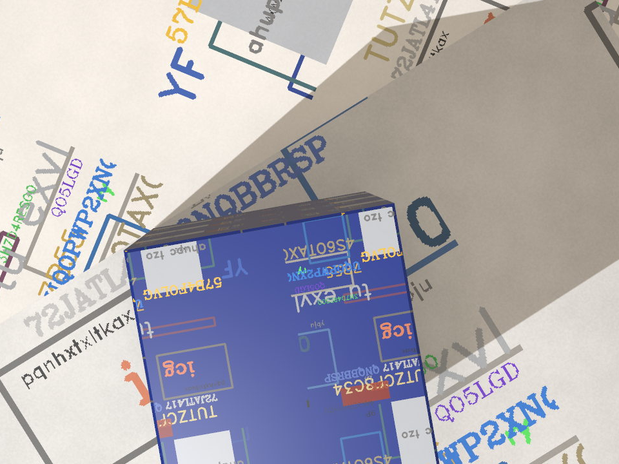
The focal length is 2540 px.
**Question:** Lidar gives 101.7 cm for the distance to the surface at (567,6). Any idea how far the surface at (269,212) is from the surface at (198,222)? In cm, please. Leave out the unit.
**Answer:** 4.9

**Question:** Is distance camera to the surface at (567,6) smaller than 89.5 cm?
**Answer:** no

